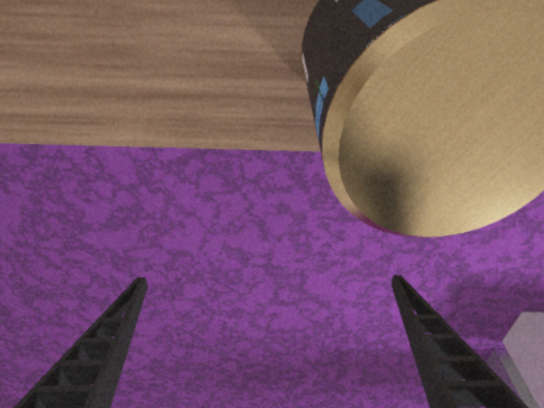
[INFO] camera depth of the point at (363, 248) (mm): 1373
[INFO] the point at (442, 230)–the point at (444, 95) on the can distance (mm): 46
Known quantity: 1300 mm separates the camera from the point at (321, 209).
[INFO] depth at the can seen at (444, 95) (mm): 93
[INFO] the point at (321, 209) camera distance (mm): 1300
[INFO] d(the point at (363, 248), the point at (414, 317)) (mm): 1332
